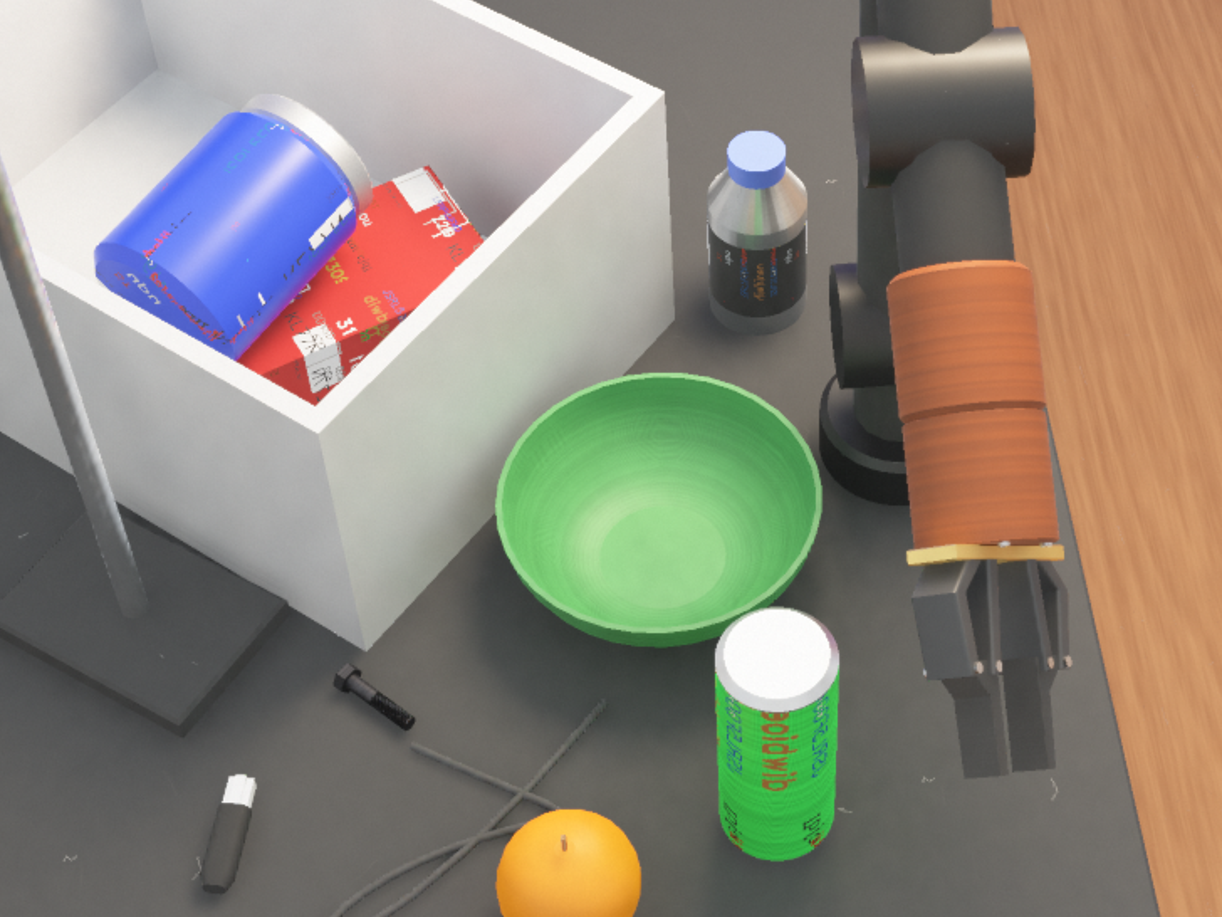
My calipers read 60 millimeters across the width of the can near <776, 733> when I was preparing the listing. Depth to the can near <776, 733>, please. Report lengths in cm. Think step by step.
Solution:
Actual size ~ 6.0 cm (from the question)
Edges: (717, 734), (836, 734)
Size in the image = 836 - 717 = 119 px
Focal length ~ 2480 px
Distance from the camera = focal length * actual size / size in the image = 2480 * 6.0 / 119 = 125.0 cm
